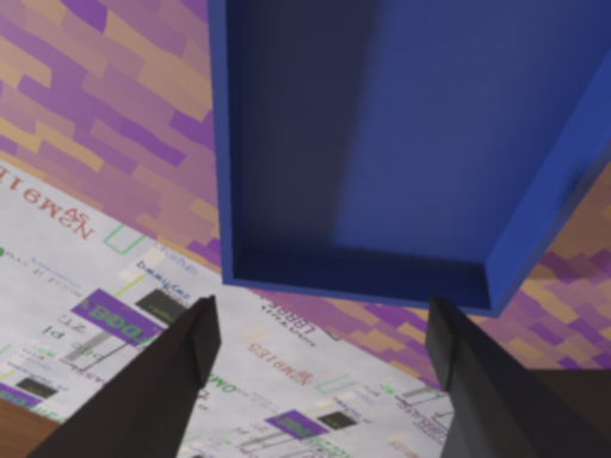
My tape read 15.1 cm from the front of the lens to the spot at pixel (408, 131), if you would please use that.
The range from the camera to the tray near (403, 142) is 15.4 cm.
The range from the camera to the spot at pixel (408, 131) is 15.1 cm.
